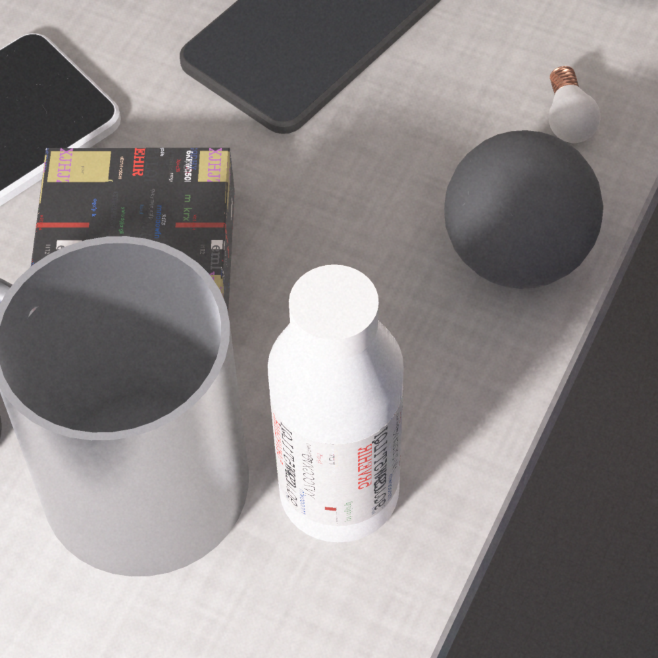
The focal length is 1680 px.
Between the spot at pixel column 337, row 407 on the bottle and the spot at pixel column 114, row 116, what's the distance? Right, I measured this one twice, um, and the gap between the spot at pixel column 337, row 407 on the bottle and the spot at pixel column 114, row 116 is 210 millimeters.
210 millimeters.
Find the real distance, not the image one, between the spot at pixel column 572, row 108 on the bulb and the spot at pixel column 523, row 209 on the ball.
About 80 millimeters.
